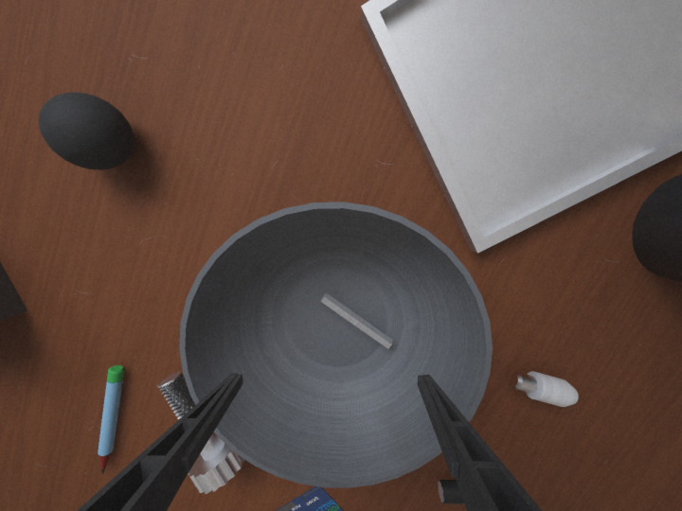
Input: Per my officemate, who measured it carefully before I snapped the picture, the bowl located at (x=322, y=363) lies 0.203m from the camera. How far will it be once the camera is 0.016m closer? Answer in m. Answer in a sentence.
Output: It works out to 0.187m.
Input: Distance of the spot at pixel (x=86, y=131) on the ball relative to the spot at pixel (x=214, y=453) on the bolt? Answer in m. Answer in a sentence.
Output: Measured point to point, the spot at pixel (x=214, y=453) on the bolt and the spot at pixel (x=86, y=131) on the ball are 0.211m apart.
